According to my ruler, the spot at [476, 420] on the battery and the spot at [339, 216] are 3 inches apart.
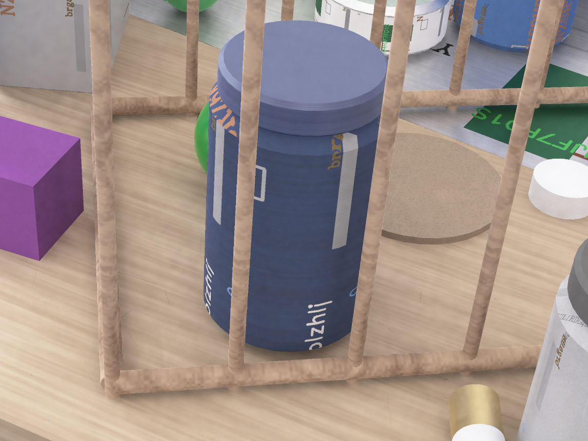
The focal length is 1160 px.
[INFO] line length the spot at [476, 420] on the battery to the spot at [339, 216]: 3 inches
